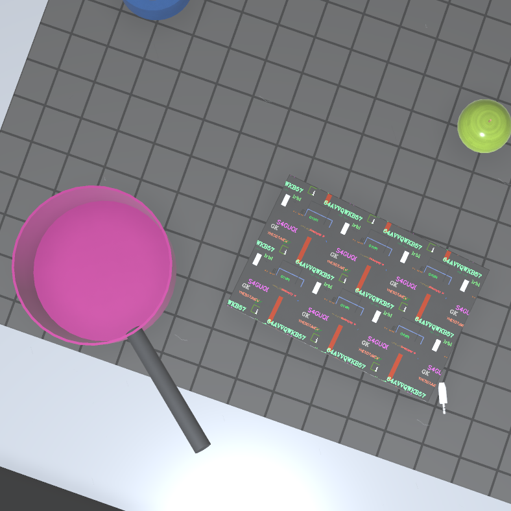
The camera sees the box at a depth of 1.57 m.
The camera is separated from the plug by 1.6 m.
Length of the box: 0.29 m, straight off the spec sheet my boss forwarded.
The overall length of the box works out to 0.29 m.
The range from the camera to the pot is 1.63 m.
